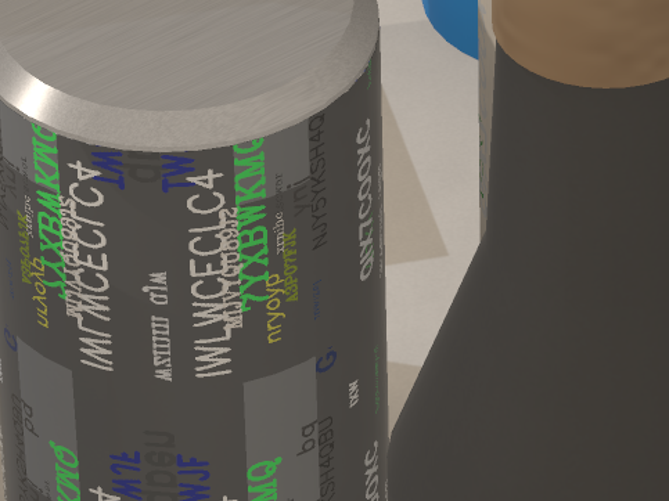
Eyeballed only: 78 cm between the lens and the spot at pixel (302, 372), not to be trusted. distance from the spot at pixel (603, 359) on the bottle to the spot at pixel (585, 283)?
1.1 cm
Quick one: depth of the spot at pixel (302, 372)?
90.6 cm
